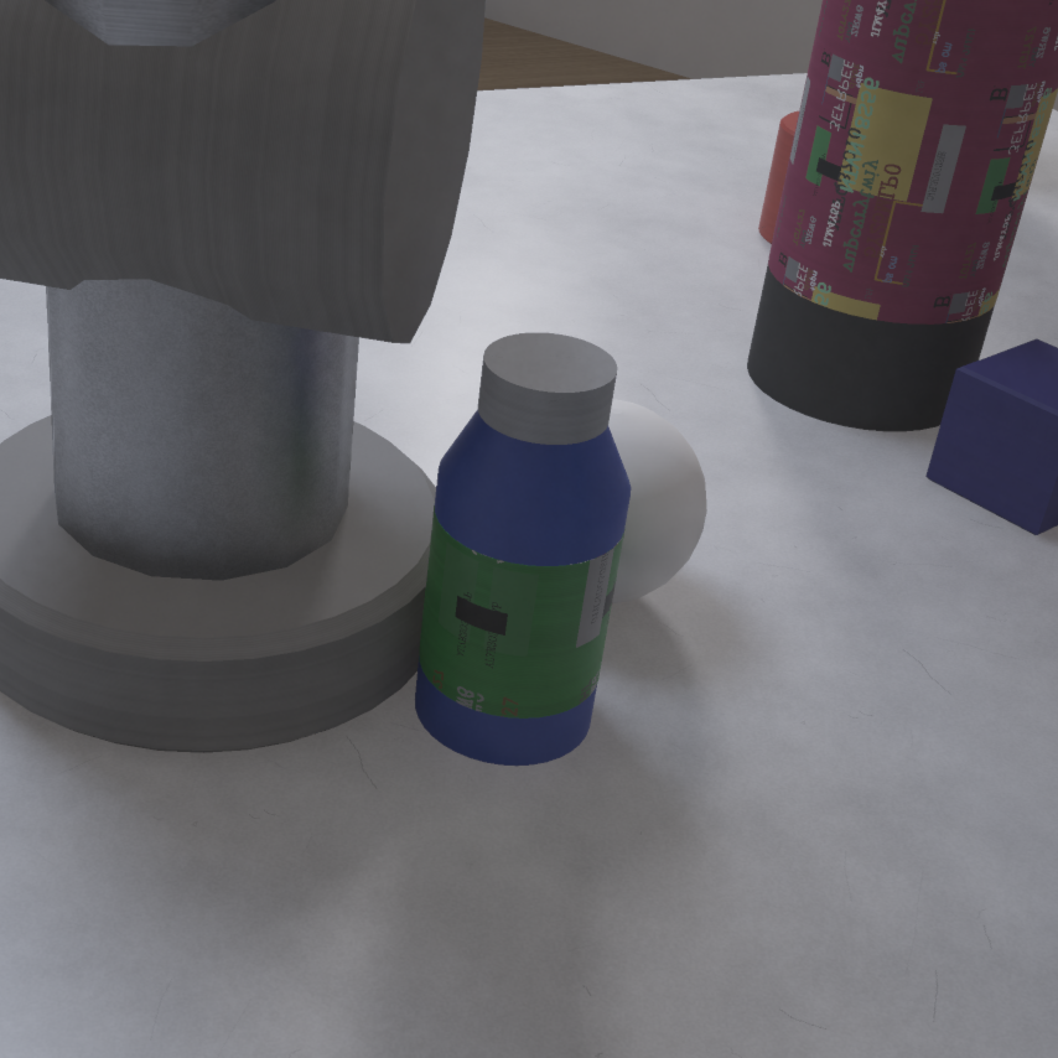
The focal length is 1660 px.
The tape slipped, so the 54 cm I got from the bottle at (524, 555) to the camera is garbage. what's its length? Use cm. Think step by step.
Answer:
Depth ≈ 39.2 cm
Endpoints: (487, 762), (558, 335)
Apparent size = √((558 - 487)² + (762 - 335)²) = 433 px
Real size = depth × apparent size / focal length = 39.2 × 433 / 1660 = 10.2 cm
